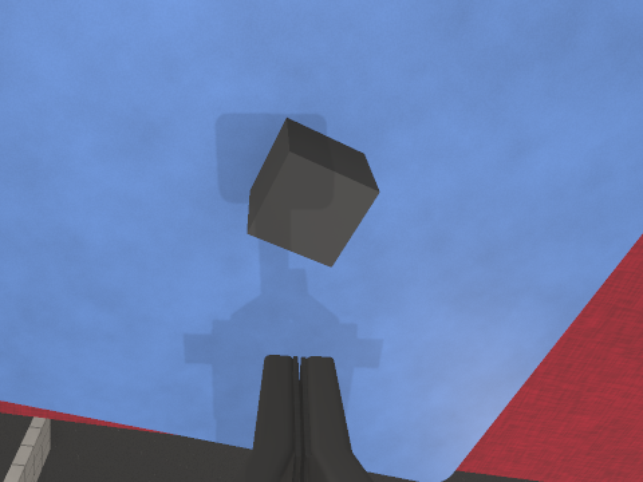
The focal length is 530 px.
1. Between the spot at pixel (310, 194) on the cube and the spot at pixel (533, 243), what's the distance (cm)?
~14.5 cm
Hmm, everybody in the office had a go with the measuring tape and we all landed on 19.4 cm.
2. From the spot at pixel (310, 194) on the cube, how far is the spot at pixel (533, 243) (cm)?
19.4 cm
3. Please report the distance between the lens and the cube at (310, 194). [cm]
~30.3 cm
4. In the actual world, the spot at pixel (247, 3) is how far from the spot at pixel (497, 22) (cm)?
~14.7 cm
